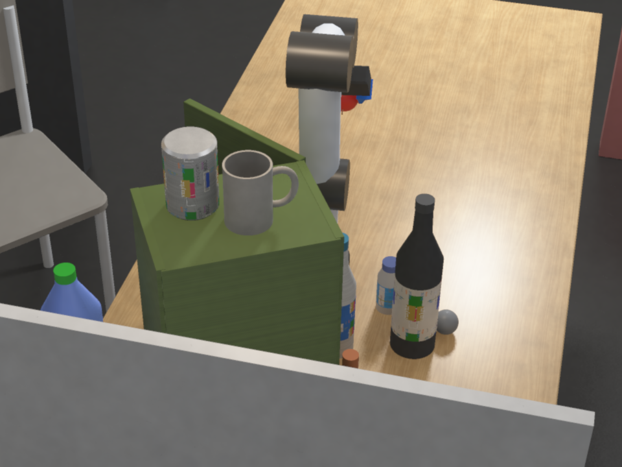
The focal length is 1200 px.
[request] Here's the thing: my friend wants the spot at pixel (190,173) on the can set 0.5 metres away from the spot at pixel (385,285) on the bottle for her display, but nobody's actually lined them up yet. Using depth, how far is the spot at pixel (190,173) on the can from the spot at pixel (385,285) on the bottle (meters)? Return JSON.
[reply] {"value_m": 0.55}
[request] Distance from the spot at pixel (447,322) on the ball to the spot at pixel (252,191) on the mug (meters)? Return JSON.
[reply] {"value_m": 0.57}
